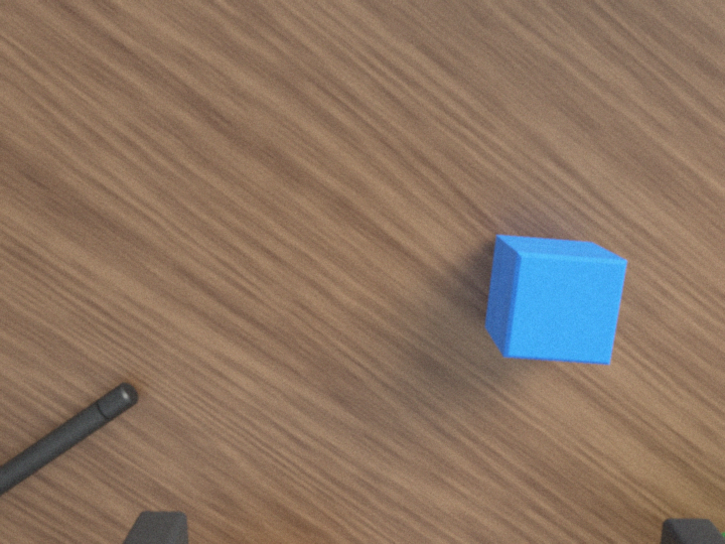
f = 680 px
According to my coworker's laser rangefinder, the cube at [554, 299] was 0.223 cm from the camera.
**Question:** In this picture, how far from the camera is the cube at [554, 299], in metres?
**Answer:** It looks closer to 0.223 m, so I'd double-check that 0.223 cm.

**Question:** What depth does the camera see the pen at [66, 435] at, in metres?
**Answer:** 0.26 m

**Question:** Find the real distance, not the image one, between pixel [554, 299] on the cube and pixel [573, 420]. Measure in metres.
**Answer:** 0.074 m

